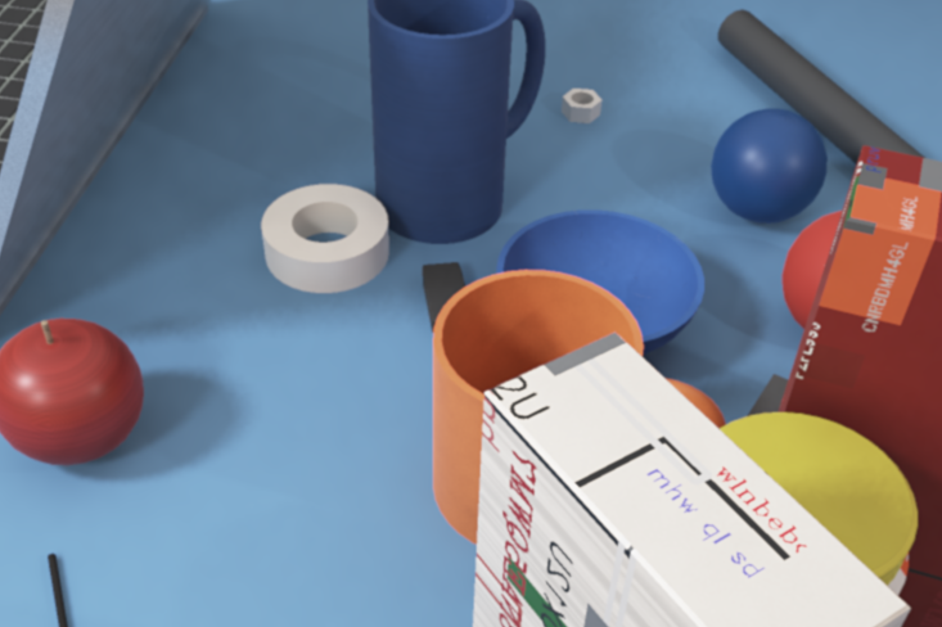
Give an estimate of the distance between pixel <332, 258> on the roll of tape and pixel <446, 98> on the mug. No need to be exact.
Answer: approx. 9cm
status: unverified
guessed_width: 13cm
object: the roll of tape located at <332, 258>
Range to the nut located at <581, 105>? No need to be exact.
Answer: approx. 65cm
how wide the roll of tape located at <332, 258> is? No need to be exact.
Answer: approx. 6cm
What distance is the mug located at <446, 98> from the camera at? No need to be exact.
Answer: approx. 52cm
